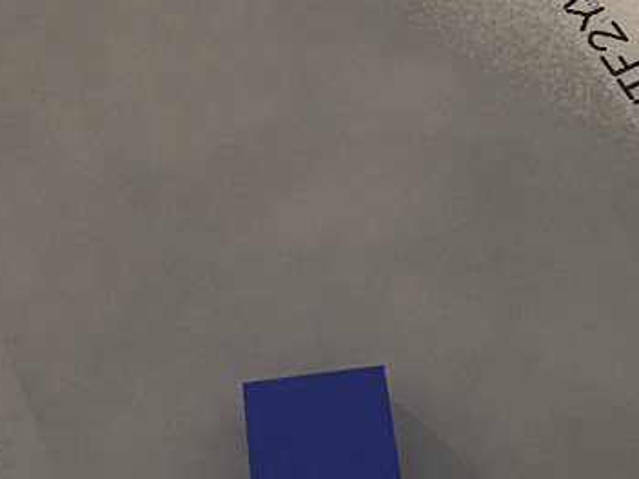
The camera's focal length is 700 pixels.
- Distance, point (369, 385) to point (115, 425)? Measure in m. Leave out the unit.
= 0.08
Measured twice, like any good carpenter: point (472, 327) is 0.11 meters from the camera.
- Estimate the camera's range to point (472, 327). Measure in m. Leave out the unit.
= 0.11
